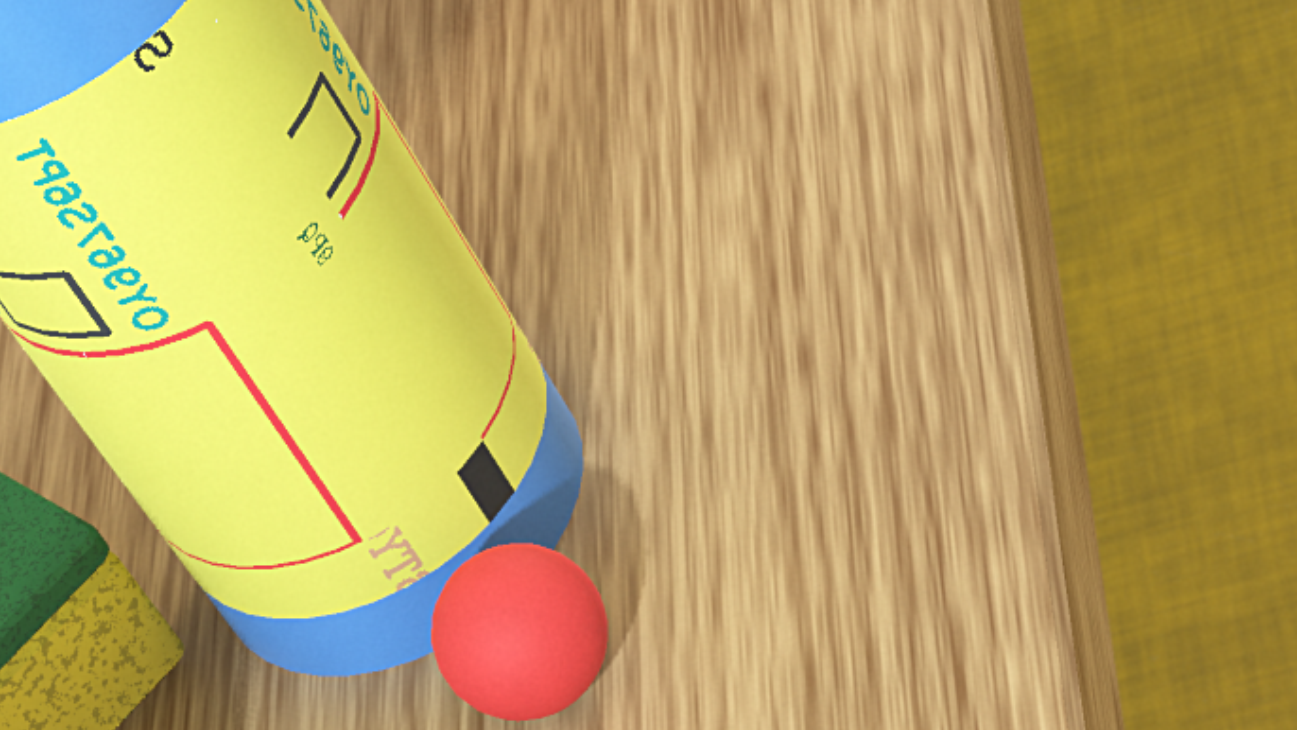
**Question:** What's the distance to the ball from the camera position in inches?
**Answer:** 22.1 in.

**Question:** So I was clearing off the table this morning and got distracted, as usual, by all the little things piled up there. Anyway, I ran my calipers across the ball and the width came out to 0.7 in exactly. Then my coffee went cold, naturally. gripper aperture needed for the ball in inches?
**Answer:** 0.7 in.

